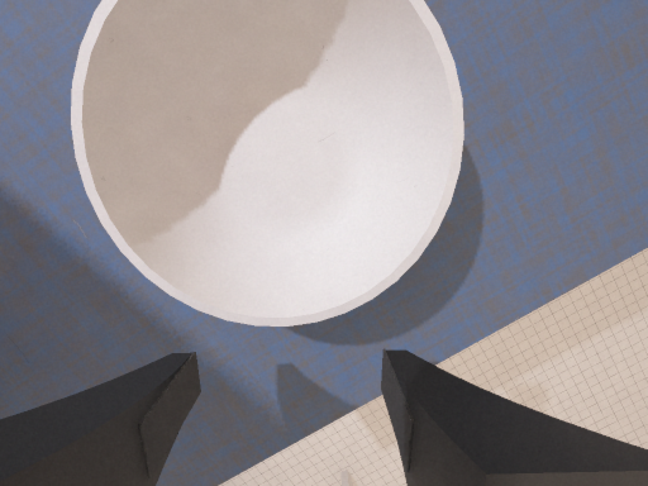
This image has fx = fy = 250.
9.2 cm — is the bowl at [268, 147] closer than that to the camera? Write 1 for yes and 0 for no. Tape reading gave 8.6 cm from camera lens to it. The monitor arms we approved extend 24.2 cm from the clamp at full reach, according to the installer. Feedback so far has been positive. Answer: 1
